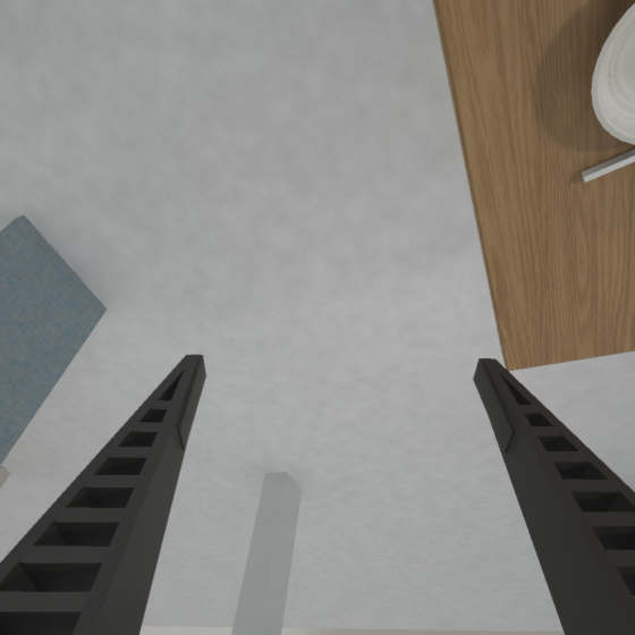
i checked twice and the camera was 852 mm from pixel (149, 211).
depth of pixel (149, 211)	852 mm
